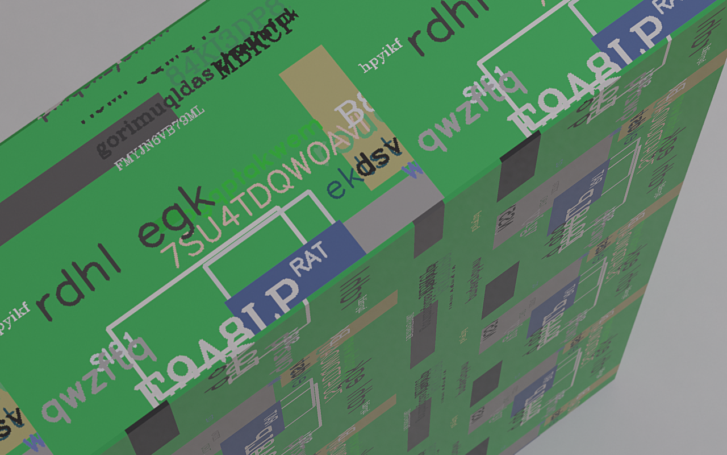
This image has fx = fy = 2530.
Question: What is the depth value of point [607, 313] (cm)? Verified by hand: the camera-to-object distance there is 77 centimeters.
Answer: 77 centimetres

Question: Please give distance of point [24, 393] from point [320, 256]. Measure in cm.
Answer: 6.8 centimetres

